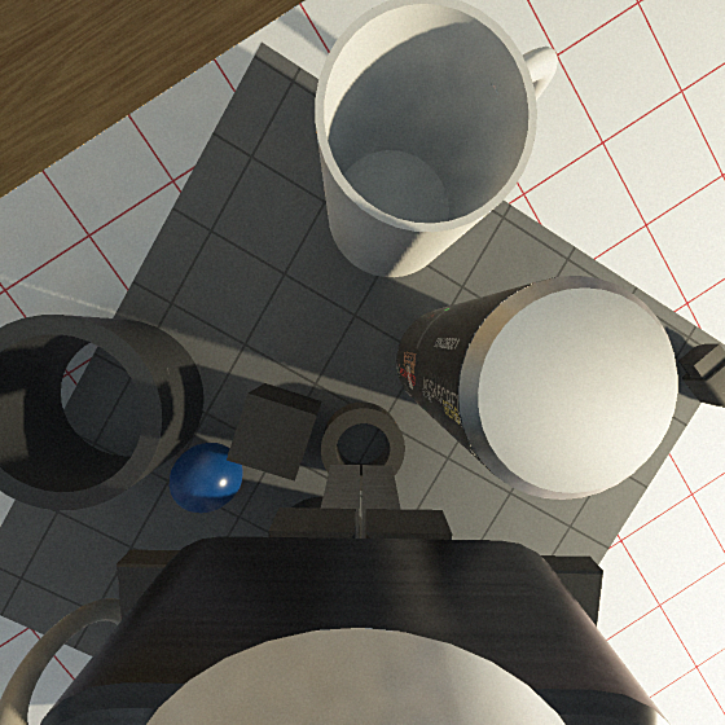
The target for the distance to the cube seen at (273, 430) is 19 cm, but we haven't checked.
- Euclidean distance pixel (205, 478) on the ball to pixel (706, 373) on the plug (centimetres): 31
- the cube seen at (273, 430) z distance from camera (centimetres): 17
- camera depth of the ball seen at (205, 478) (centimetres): 18
